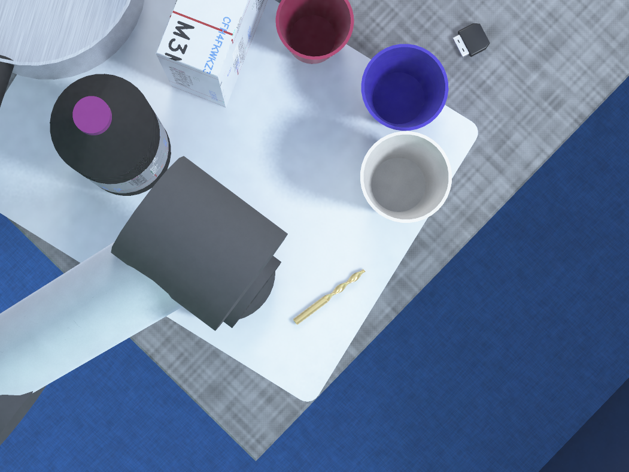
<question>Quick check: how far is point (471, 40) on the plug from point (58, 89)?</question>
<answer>41 cm</answer>
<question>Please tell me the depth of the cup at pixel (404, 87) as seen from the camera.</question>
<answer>164 cm</answer>
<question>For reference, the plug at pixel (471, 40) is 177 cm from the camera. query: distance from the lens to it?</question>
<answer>177 cm</answer>
